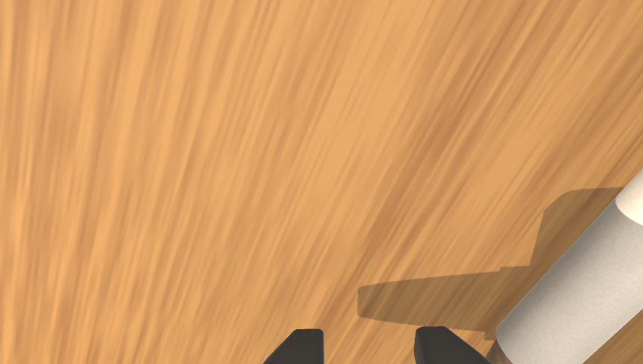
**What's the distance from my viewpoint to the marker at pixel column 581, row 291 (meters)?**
0.101 m.

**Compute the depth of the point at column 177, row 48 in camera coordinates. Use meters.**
0.086 m.

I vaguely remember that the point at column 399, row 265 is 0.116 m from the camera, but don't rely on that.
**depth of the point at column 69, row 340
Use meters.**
0.122 m.

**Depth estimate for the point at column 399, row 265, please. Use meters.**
0.114 m.

